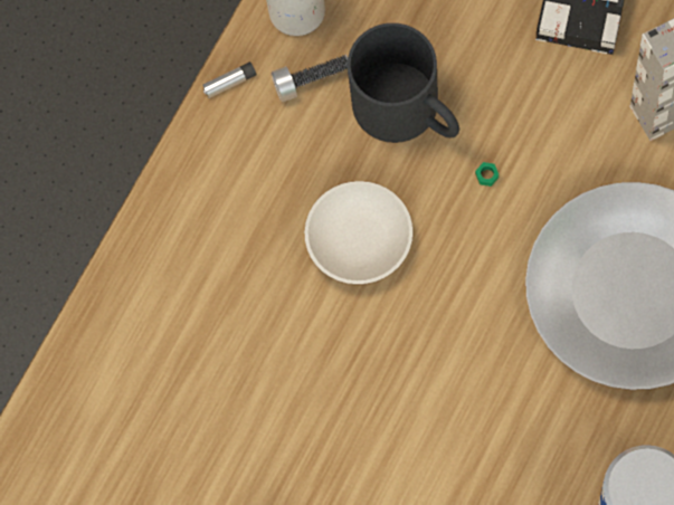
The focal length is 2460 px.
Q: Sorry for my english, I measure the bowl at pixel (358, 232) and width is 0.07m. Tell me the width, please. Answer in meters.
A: 0.07 m
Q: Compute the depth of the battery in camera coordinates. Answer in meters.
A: roughly 1.66 m
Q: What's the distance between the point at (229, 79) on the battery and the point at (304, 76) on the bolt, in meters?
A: roughly 0.05 m
